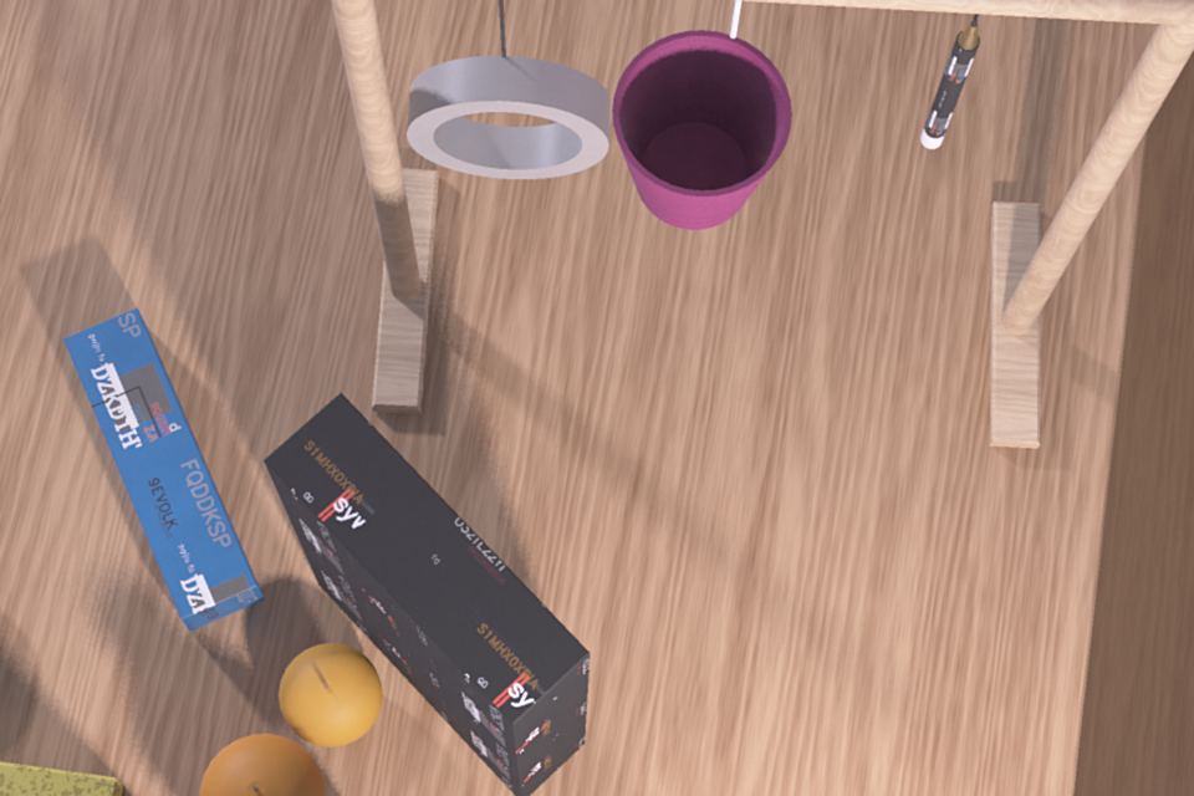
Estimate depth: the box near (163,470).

Around 1.49m

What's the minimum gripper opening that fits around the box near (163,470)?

Around 0.05m

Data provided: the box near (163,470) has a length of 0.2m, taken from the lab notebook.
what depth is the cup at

Around 1.27m

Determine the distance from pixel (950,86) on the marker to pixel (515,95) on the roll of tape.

Around 0.22m

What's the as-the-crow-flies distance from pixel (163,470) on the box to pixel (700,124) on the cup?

Around 0.45m

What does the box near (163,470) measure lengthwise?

0.2m

